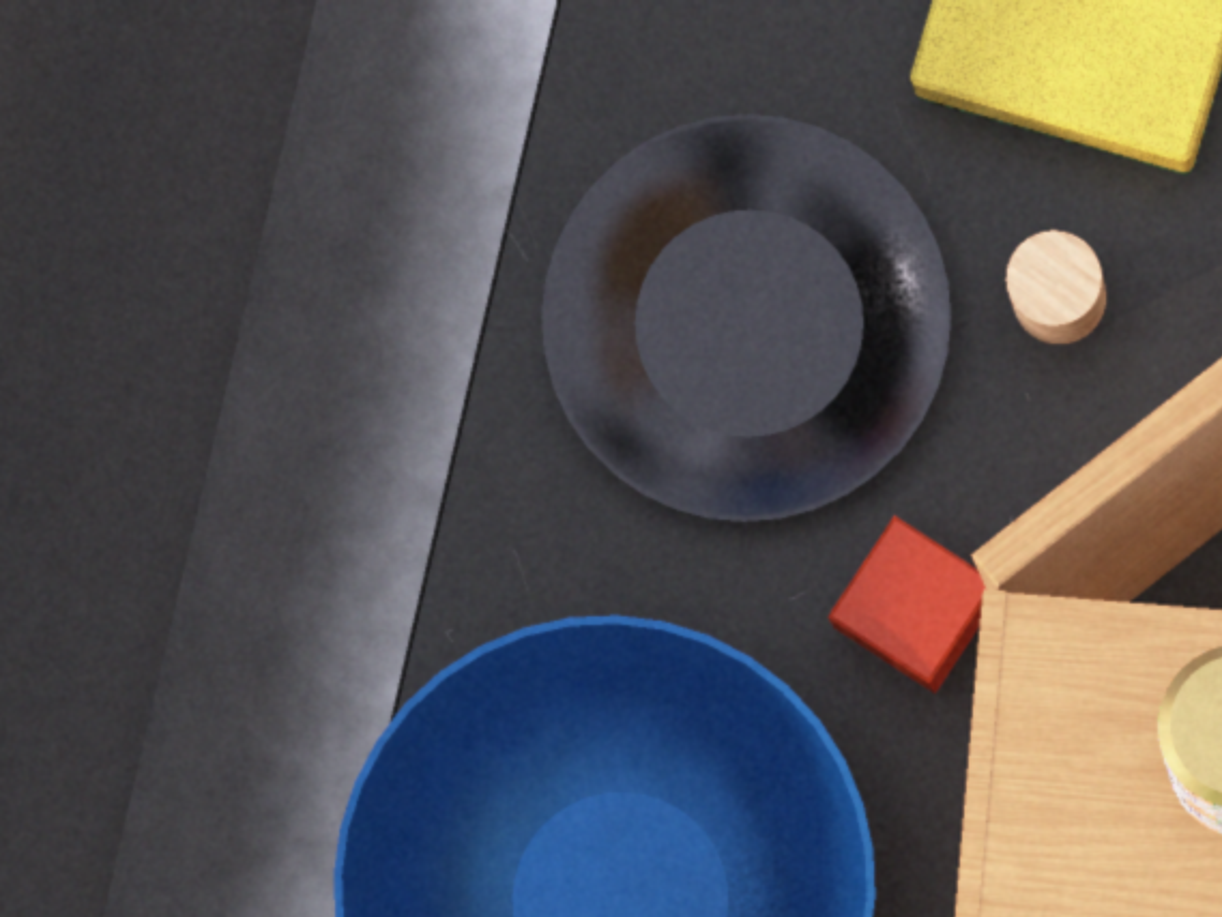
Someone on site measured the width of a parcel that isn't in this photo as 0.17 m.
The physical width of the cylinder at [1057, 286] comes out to 0.04 m.
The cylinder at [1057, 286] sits 3.63 m from the camera.
